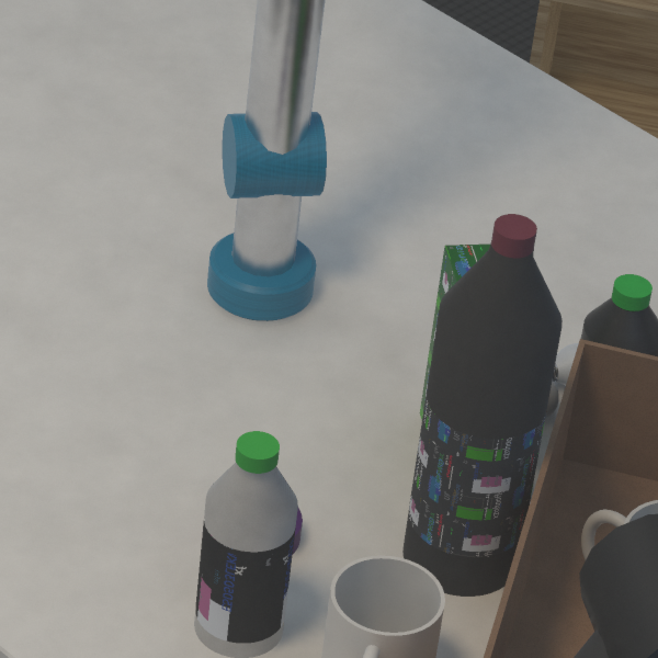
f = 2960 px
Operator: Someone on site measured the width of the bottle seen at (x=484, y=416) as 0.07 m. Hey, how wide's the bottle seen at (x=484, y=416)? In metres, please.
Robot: 0.07 m, as you mentioned.
